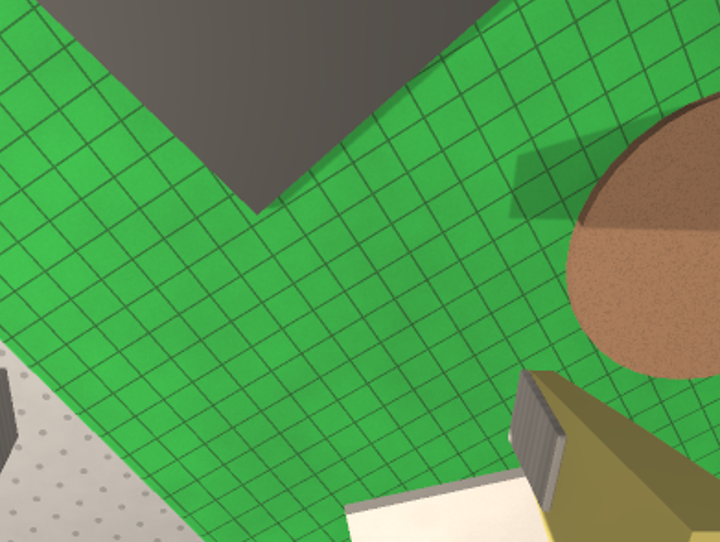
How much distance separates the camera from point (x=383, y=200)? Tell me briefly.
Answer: Roughly 0.222 m.
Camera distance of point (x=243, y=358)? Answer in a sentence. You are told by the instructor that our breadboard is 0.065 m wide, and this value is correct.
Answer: It's about 0.239 m away.
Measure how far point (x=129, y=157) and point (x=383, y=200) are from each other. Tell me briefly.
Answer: About 0.077 m, straight-line.
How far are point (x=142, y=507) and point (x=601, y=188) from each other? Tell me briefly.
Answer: Roughly 1.37 m.
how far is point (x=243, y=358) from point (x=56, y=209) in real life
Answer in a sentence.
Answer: It comes to 0.078 m.
